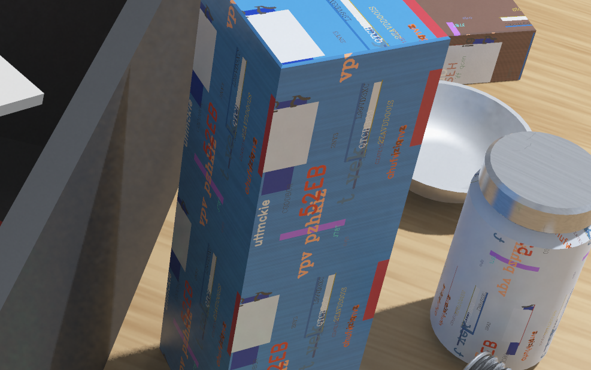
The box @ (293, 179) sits 45.2 centimetres from the camera.
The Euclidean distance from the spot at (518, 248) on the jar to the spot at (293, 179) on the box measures 14.1 centimetres.
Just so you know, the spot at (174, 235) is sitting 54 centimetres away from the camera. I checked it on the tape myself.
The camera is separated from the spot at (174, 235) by 54 centimetres.
